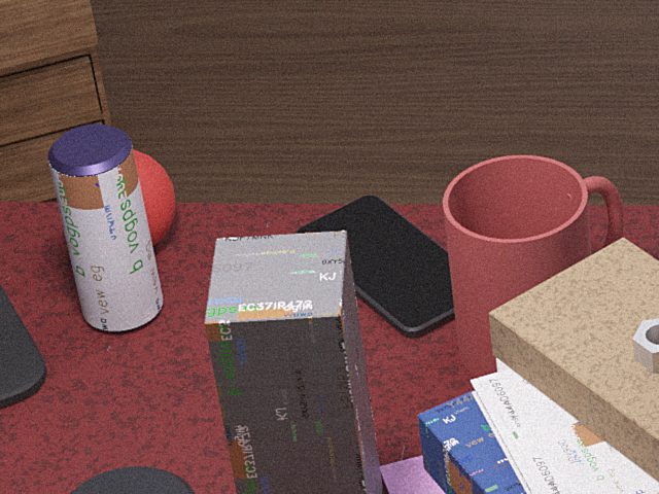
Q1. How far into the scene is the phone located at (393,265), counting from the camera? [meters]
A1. 1.64

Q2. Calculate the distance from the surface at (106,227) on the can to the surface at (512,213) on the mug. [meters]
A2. 0.25

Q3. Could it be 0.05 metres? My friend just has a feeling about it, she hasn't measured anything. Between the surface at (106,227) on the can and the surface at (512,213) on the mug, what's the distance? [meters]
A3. 0.25

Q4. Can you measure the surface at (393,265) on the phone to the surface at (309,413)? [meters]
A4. 0.3

